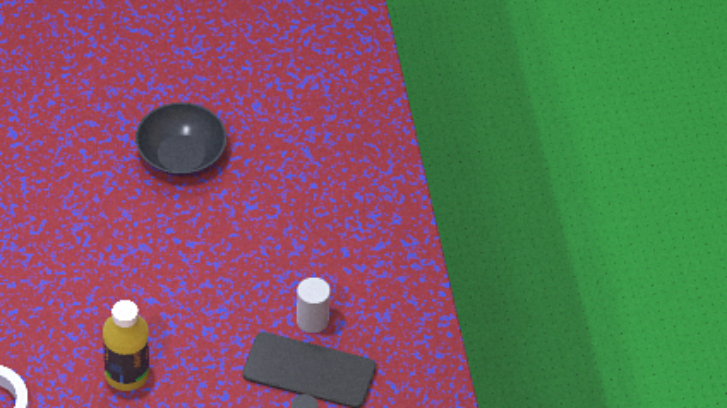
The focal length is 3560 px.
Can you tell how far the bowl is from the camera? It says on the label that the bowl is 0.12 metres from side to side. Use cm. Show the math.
Actual span = 12.0 cm (from the question)
Edges: (136, 139), (225, 139)
Span in the image = 225 − 136 = 89 px
Depth = focal length × actual span ÷ span in the image = 3560 × 12.0 ÷ 89 = 480.0 cm
